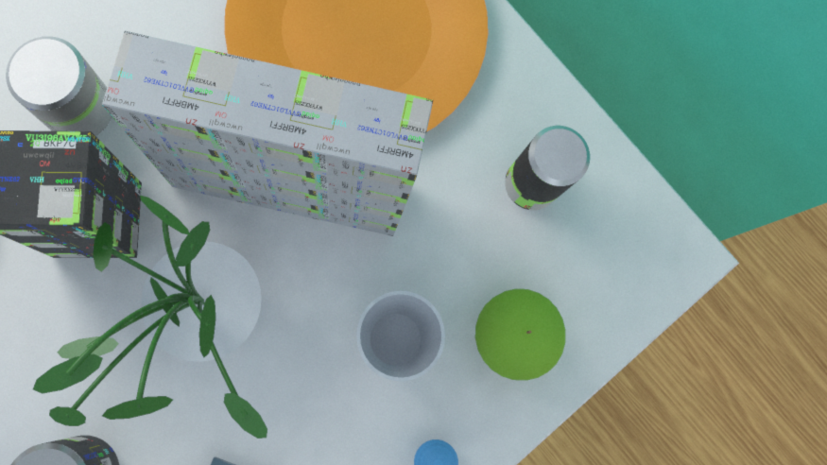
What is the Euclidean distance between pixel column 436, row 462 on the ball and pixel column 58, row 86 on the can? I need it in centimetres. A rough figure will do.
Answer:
around 46 centimetres
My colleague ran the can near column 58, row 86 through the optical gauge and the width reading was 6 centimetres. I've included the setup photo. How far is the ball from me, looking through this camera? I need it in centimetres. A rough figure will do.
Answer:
around 86 centimetres
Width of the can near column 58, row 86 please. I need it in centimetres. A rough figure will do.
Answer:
6 centimetres
